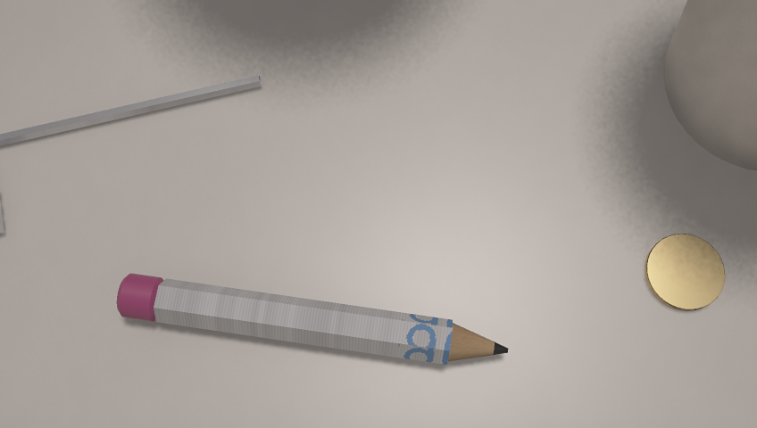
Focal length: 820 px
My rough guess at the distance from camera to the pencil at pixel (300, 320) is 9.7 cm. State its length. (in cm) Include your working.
Depth ≈ 19.0 cm
Edges: (118, 294), (507, 350)
Span in the image = √((507 - 118)² + (350 - 294)²) = 393 px
Real span = depth · span in the image / focal length = 19.0 · 393 / 820 = 9.1 cm
